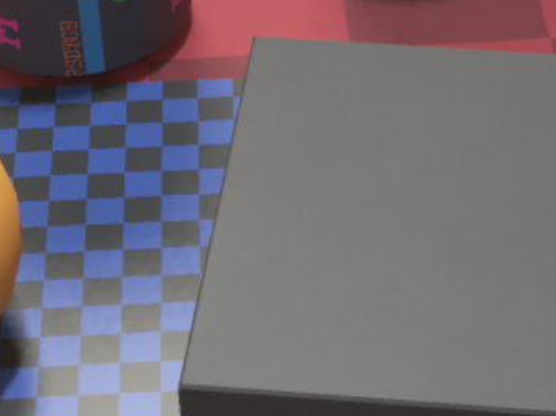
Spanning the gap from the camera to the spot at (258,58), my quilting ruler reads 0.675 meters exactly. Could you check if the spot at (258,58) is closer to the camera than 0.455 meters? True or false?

false

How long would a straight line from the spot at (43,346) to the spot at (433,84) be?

0.151 meters

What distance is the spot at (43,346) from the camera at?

0.648 meters

